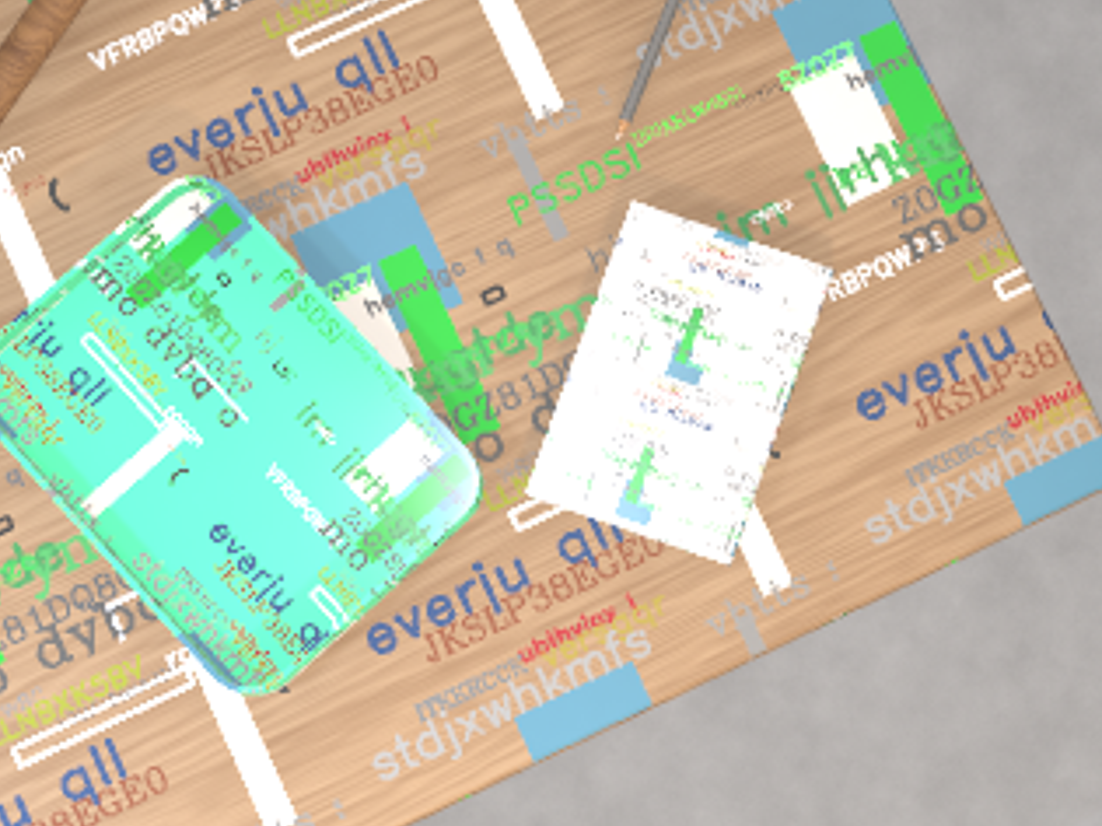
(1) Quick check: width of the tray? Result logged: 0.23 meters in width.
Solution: 0.23 meters
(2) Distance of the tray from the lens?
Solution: approximately 1.47 meters
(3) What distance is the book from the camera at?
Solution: approximately 1.47 meters
